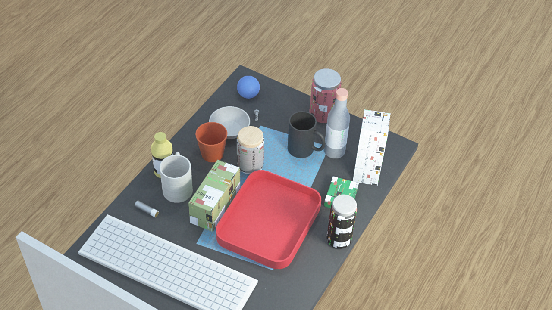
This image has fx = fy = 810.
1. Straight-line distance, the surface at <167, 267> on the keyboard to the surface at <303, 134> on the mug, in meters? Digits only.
0.51
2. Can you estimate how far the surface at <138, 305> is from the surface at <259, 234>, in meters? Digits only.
0.45
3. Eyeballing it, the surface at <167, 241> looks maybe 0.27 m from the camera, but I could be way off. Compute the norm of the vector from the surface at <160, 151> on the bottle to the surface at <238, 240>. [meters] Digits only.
0.31
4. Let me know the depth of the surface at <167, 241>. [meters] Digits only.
2.03
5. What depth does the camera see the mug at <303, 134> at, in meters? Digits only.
2.17
